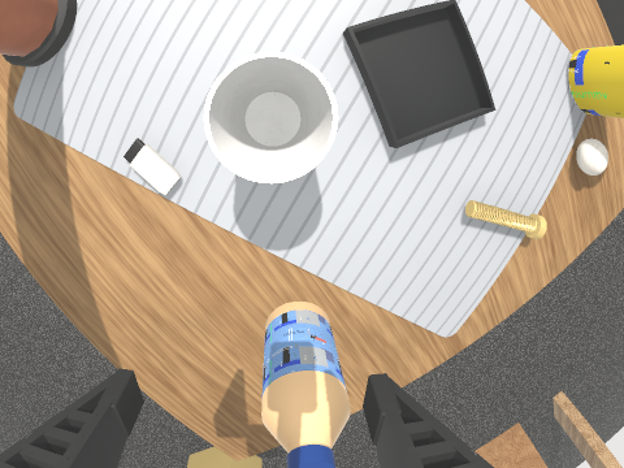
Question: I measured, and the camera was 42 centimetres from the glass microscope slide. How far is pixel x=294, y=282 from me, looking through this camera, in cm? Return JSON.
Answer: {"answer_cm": 29.9}

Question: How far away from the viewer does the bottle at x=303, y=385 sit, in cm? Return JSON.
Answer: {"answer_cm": 20.2}

